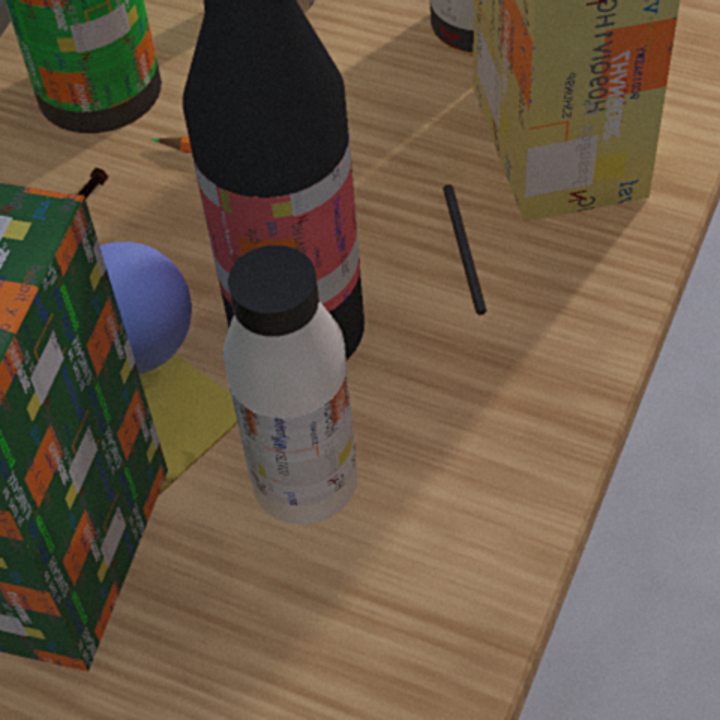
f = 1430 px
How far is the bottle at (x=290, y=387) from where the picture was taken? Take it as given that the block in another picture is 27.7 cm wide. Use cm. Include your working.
Real size ≈ 4.2 cm
Edges: (231, 392), (347, 376)
Size in pixels = √((347 - 231)² + (392 - 376)²) = 117 px
Distance = focal length × real size / size in pixels = 1430 × 4.2 / 117 = 51.3 cm
